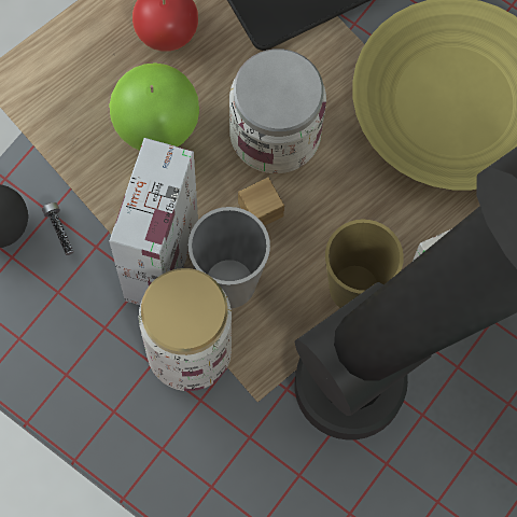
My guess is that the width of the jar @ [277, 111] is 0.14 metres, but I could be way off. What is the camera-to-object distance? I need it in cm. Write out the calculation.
True size ≈ 8.2 cm
Opposite edges: (229, 110), (324, 110)
Apparent size = 324 − 229 = 95 px
Focal length ≈ 1420 px
Depth = focal length × true size ÷ apparent size = 1420 × 8.2 ÷ 95 = 122.6 cm
